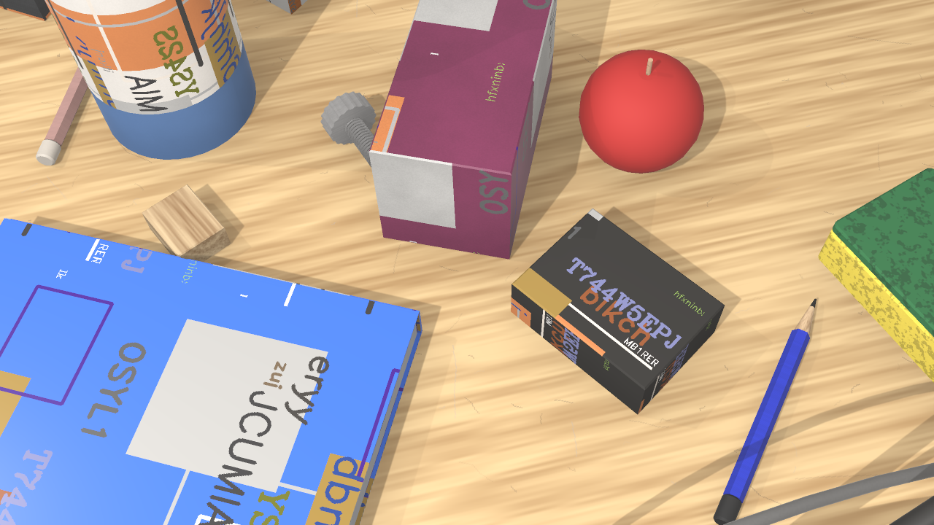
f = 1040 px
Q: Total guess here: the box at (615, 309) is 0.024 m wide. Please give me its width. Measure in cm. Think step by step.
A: Distance ~ 50.5 cm
Opposite edges: (547, 251), (684, 362)
Size in pixels = sqrt((684 - 547)**2 + (362 - 251)**2) = 176 px
True size = distance * size in pixels / focal length = 50.5 * 176 / 1040 = 8.5 cm
